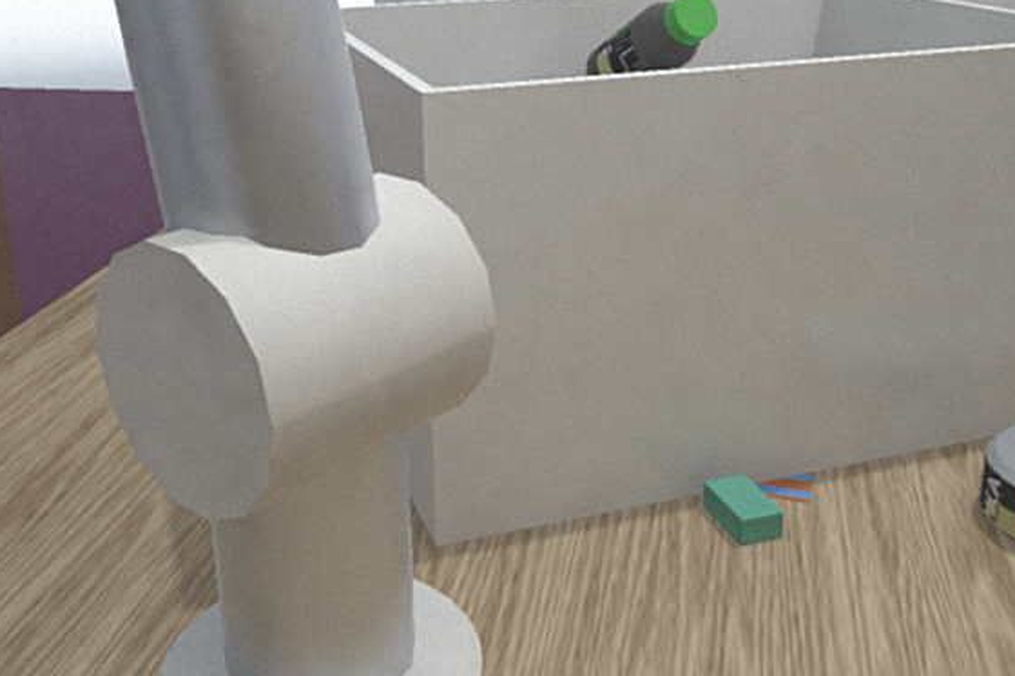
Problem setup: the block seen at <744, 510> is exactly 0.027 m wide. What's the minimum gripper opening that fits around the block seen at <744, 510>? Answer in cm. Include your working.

Physical size = 2.7 cm, as given
No estimate is needed, so the answer is 2.7 cm.
